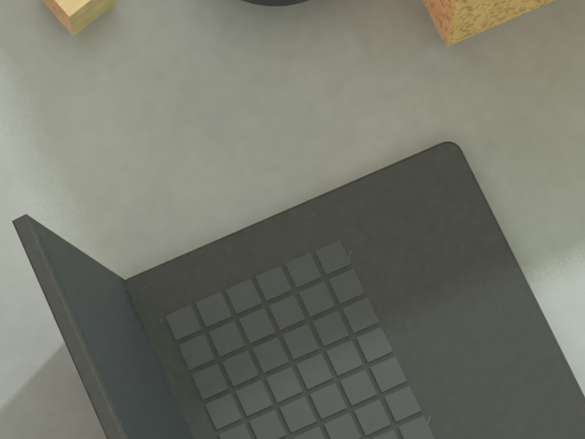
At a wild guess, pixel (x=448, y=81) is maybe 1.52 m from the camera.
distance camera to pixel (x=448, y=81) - 1.38 m
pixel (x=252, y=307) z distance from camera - 1.33 m
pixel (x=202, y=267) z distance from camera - 1.34 m
